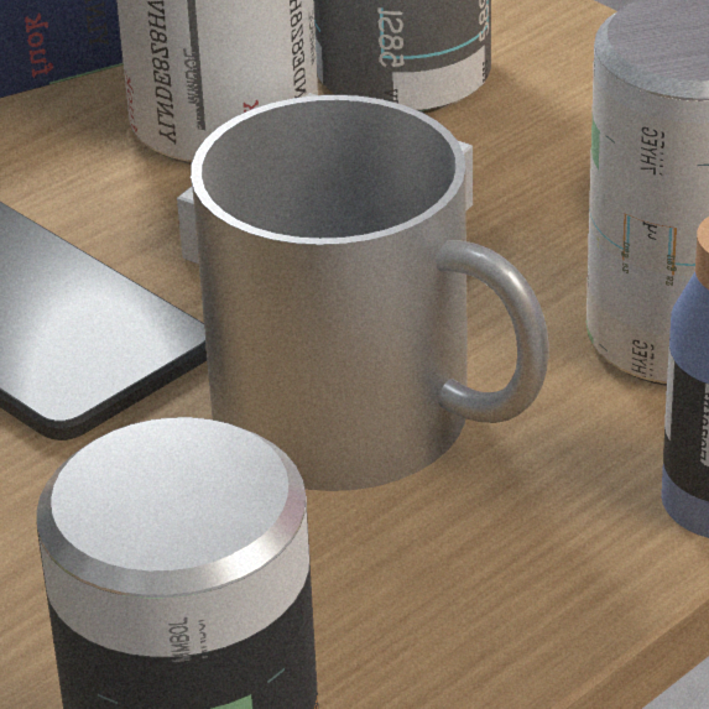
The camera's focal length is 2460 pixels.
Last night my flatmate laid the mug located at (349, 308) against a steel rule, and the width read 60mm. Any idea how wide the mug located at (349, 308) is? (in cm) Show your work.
True span ~ 6.0 cm (as stated)
There's nothing to calculate: the width is 6.0 cm.
